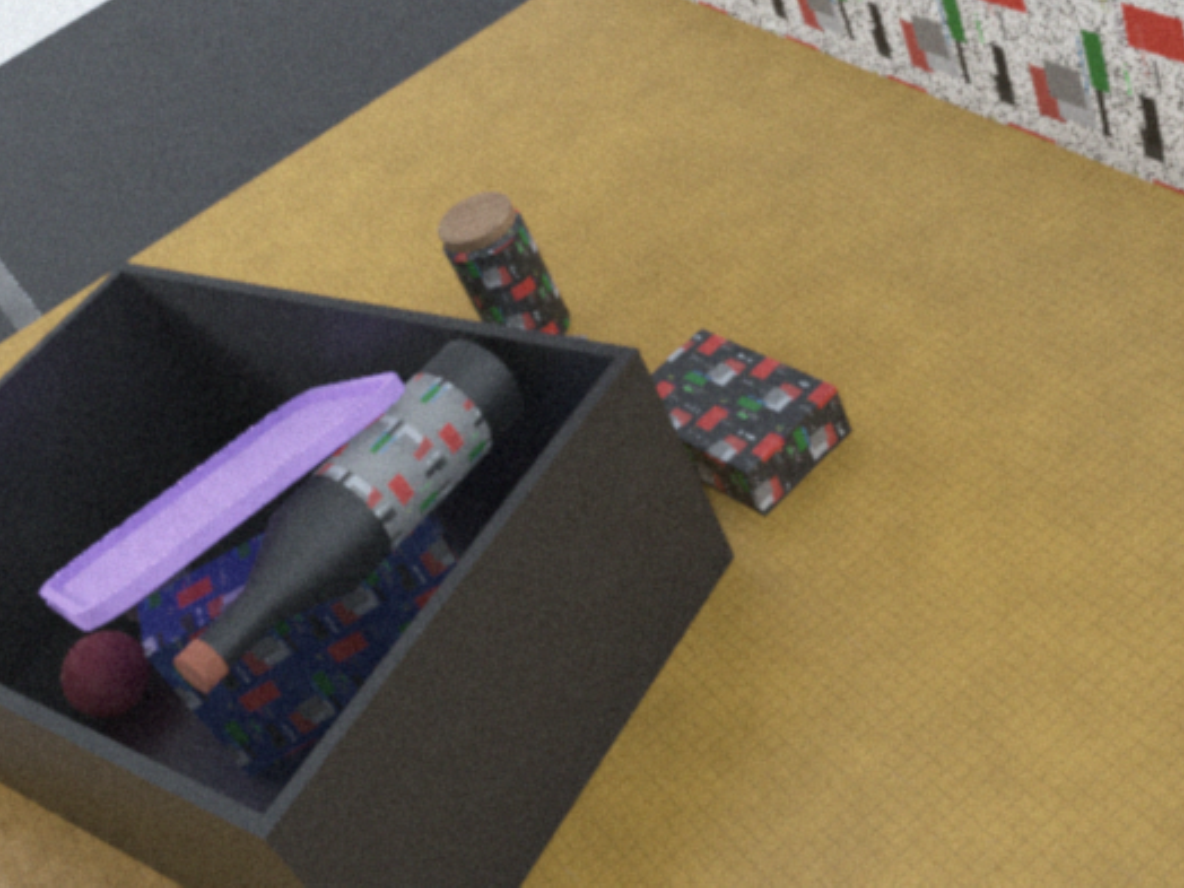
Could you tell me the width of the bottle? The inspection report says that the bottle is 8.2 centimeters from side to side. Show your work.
Physical size = 8.2 cm (from the question)
There's nothing to calculate: the width is 8.2 cm.
